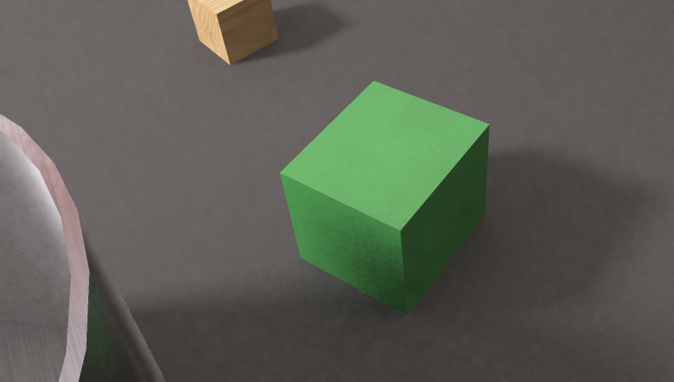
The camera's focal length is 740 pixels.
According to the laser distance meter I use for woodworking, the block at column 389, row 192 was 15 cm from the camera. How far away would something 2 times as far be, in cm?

30 cm

